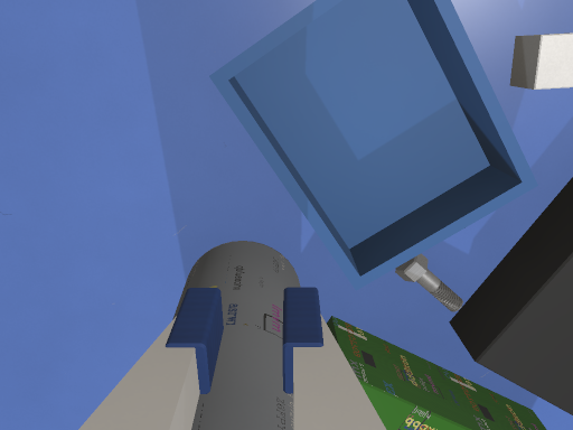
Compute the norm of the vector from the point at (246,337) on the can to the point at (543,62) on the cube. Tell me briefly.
Looks like 0.143 m.
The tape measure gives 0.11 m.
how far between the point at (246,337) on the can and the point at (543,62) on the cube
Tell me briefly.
Straight line: 0.11 m.
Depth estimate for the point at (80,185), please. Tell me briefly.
0.15 m from the camera.
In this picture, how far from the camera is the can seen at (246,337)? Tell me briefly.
0.105 m.
